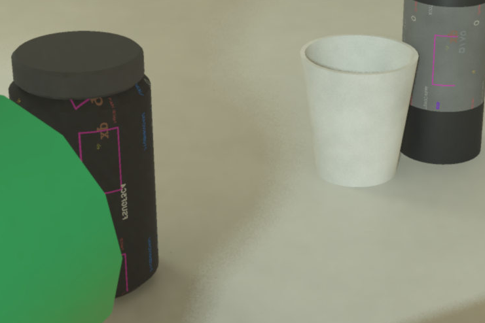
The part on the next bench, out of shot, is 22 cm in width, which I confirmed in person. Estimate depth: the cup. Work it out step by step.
Actual size ≈ 6.5 cm
Endpoints: (308, 110), (407, 110)
Apparent size = 407 - 308 = 99 px
Focal length ≈ 1260 px
Distance from the camera = focal length · actual size / apparent size = 1260 · 6.5 / 99 = 82.7 cm
